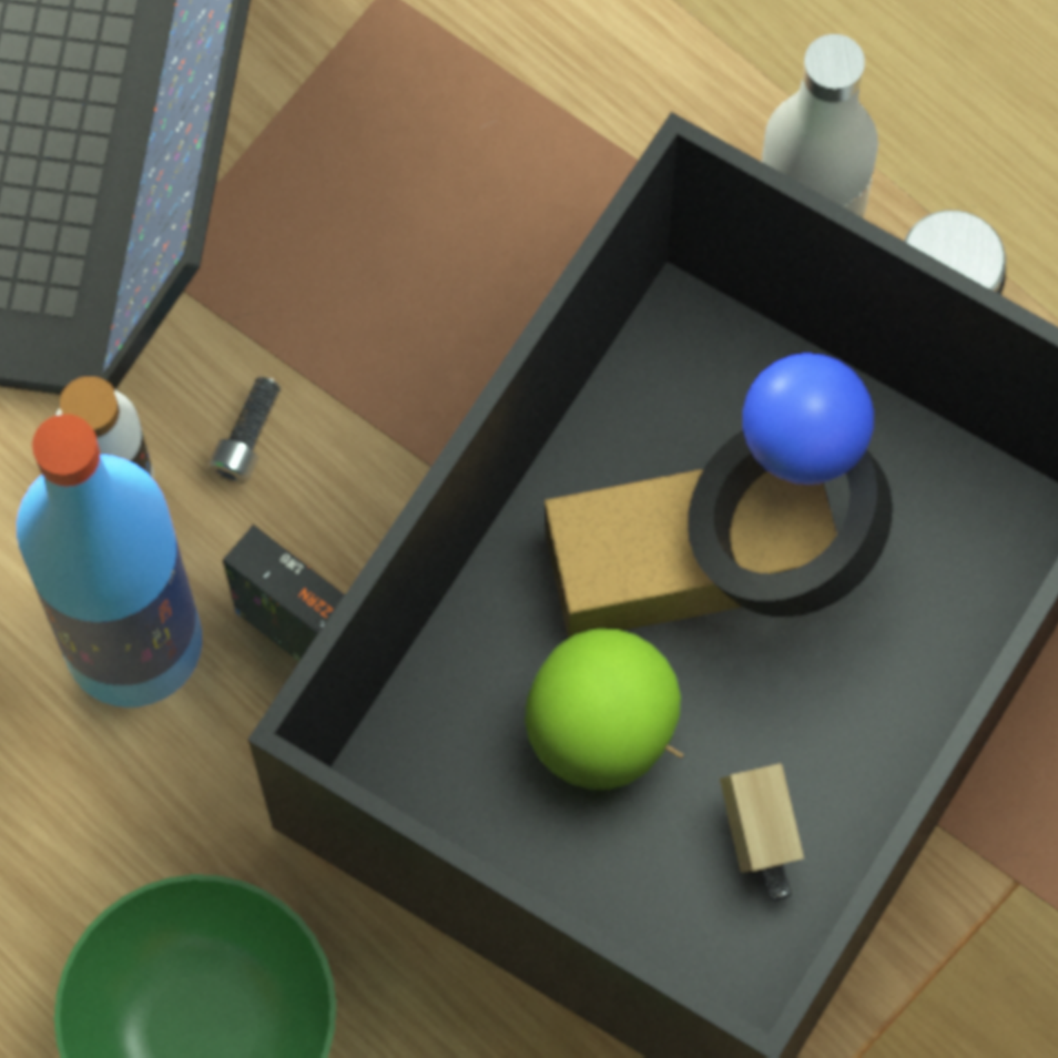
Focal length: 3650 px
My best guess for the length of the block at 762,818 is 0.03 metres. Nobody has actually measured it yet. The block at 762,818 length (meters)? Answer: It's 0.05 metres long.
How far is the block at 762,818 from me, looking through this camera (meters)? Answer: The block at 762,818 sits about 1.89 metres away.
